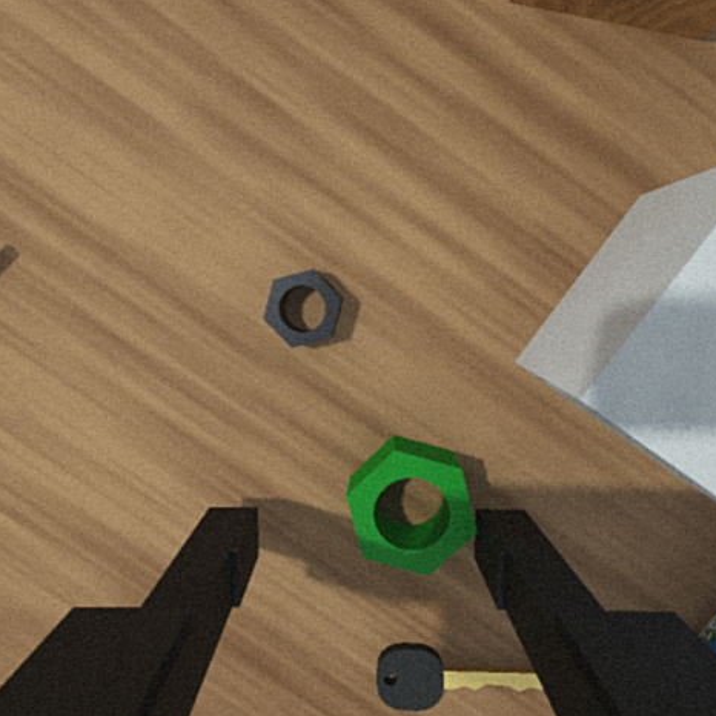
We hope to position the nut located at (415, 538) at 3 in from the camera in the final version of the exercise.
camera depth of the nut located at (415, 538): 6.3 in
